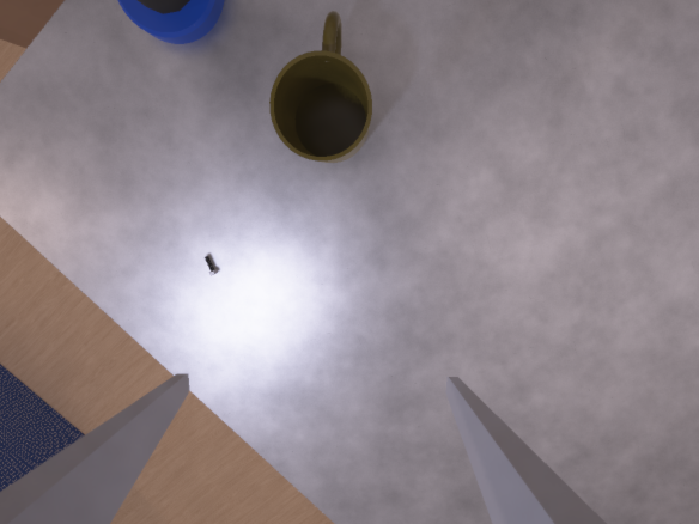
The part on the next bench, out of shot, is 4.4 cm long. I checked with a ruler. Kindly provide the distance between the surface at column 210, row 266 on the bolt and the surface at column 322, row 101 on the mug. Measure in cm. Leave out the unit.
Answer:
19.6
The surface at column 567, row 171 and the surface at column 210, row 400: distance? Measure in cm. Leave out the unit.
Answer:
44.7
